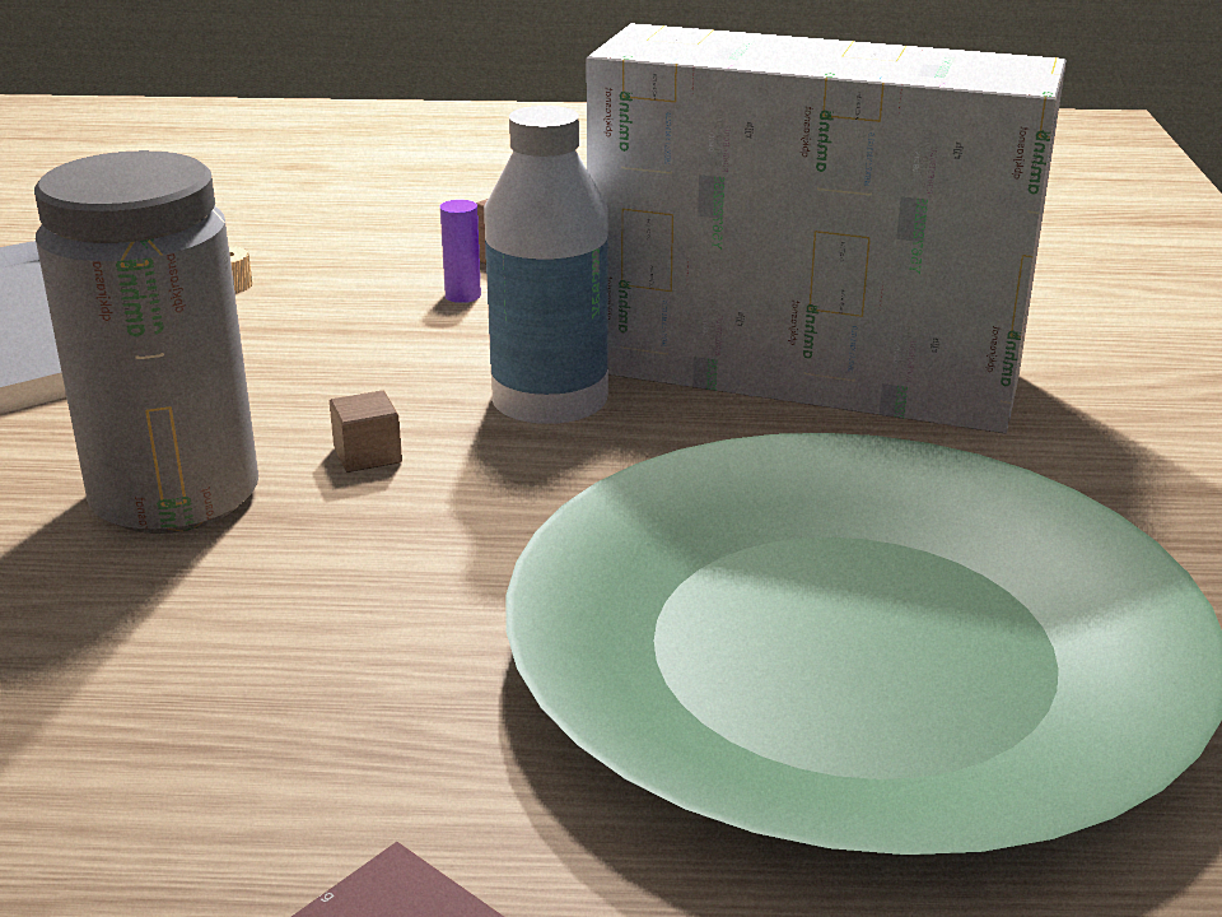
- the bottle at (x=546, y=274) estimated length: 14.1 cm
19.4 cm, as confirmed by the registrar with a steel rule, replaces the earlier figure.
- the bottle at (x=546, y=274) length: 19.4 cm
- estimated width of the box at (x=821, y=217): 27.2 cm
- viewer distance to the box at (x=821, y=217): 91.5 cm
